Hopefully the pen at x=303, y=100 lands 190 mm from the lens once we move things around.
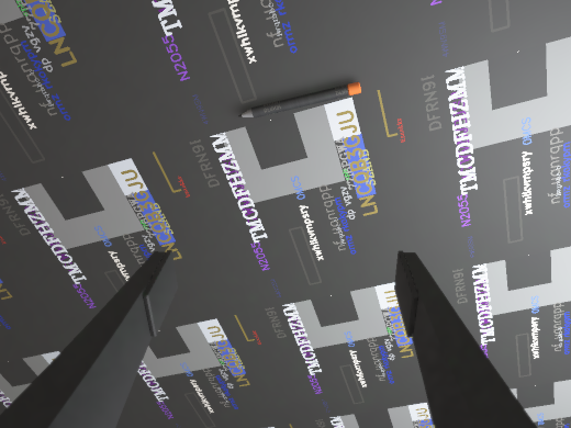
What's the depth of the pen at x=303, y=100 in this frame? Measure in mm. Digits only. 383
